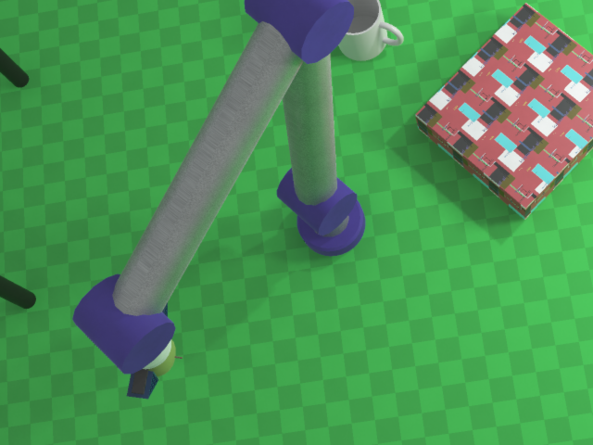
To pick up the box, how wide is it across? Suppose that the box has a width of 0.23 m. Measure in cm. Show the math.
True size = 23.0 cm (from the question)
Answer: 23.0 cm
